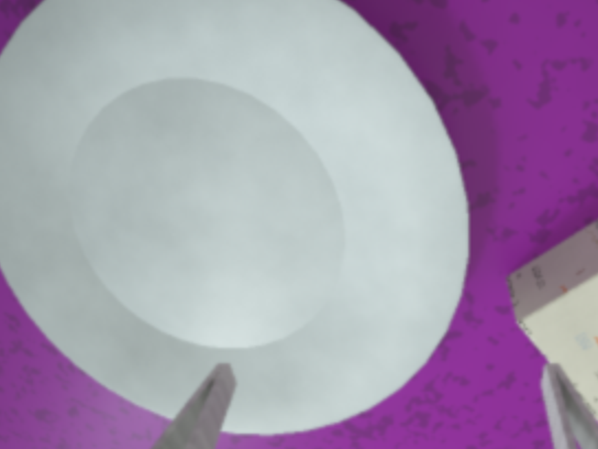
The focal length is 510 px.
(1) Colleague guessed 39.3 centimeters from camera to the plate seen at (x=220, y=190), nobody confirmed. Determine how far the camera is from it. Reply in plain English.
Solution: Its depth is about 23.9 centimeters.
